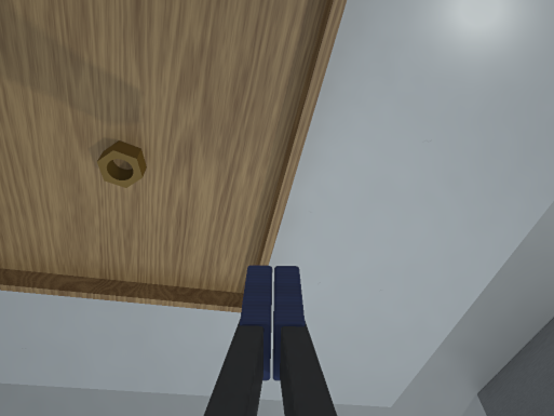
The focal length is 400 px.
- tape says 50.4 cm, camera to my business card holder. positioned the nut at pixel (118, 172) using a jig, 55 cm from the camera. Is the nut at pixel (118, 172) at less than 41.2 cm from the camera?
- no
